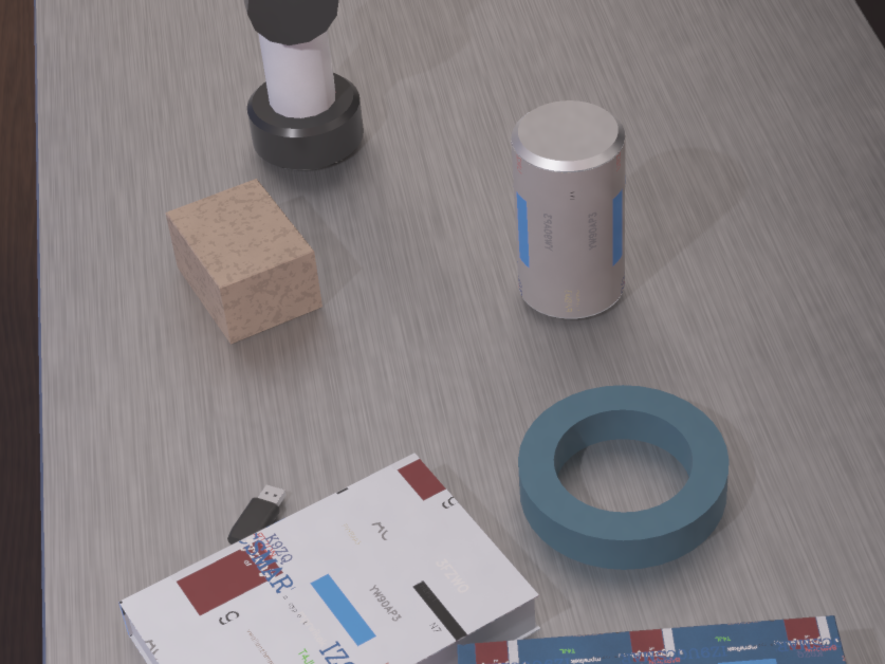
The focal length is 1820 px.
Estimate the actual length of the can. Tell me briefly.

About 133 millimeters.

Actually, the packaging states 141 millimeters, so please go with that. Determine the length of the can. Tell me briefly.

141 millimeters.

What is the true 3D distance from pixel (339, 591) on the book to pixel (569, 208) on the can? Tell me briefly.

I get 282 millimeters.

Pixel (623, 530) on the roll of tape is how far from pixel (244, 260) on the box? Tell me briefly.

316 millimeters

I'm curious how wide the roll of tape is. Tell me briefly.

120 millimeters

